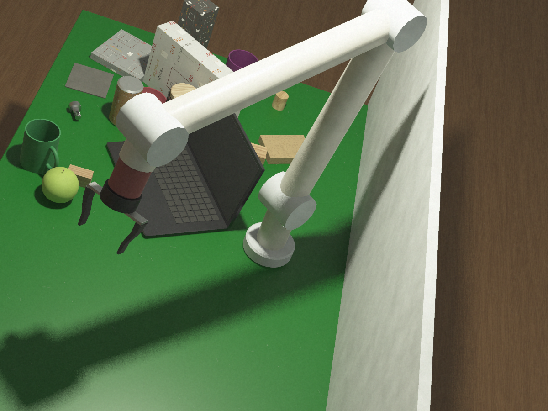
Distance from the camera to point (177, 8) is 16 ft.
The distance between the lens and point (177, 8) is 16 ft.
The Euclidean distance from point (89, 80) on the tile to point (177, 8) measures 6.1 ft.
